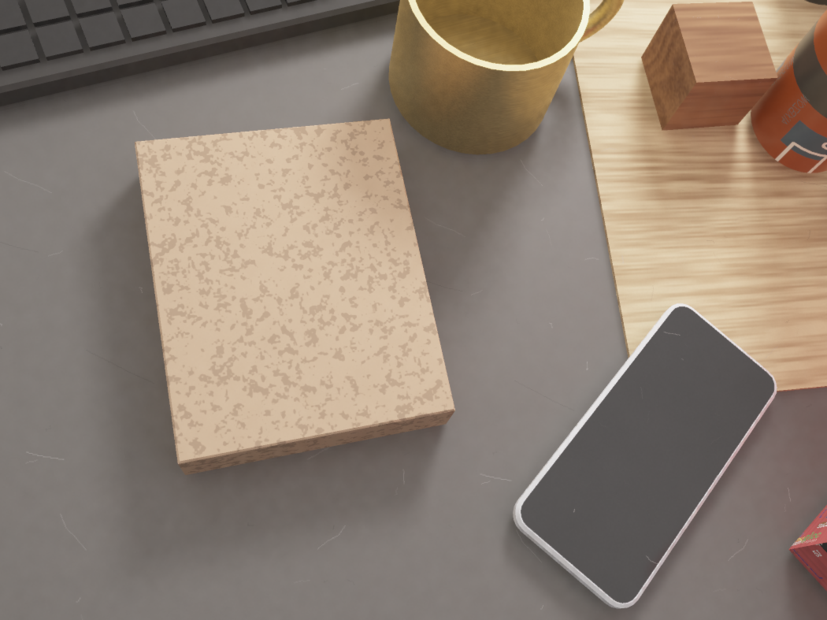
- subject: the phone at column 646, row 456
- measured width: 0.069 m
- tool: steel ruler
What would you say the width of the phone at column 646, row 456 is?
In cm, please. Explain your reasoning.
Real size ~ 6.9 cm (your figure)
No estimate is needed, so the answer is 6.9 cm.
